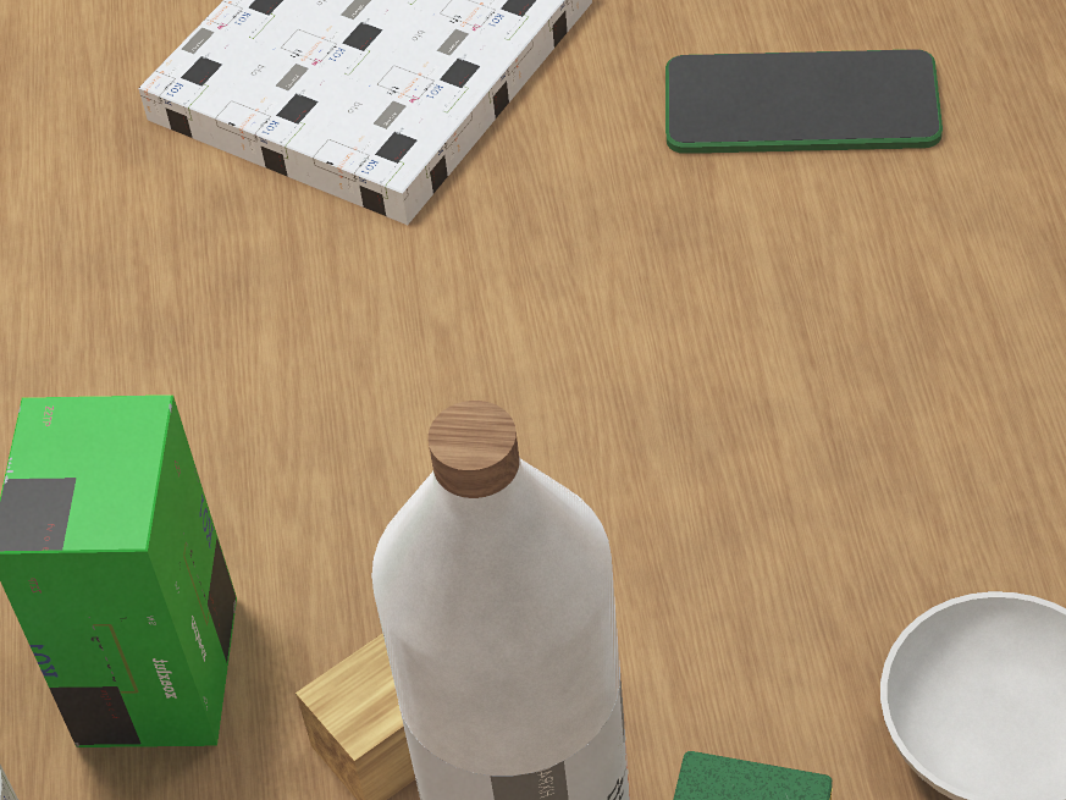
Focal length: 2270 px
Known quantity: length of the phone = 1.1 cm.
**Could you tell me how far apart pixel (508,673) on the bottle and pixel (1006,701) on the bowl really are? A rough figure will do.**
Close to 33 cm.

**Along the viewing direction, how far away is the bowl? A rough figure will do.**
Approximately 105 cm.

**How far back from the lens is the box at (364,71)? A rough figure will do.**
That's 129 cm.

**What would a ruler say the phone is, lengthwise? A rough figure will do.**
1.1 cm can't be right. It looks like about 15 cm.

